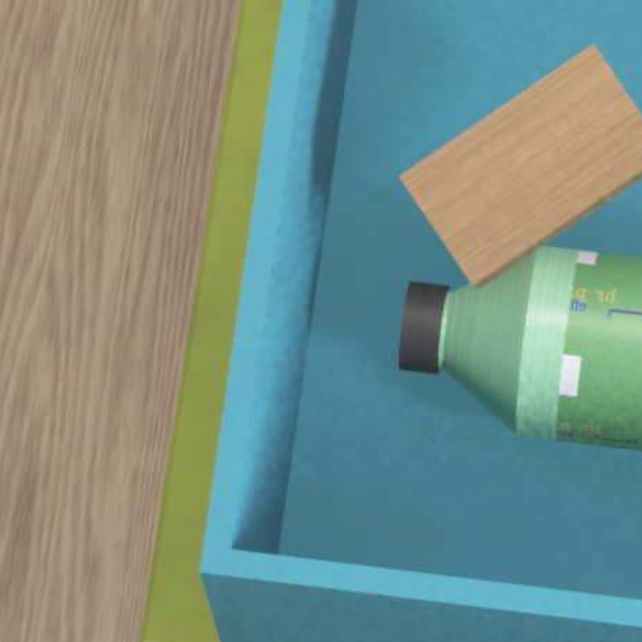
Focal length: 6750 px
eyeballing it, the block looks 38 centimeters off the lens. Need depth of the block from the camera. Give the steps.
Physical size ≈ 7.5 cm
Endpoints: (438, 232), (631, 101)
Size in pixels = sqrt((631 - 438)^2 + (232 - 101)^2) = 233 px
Distance from the camera = focal length * physical size / size in pixels = 6750 * 7.5 / 233 = 217.3 cm
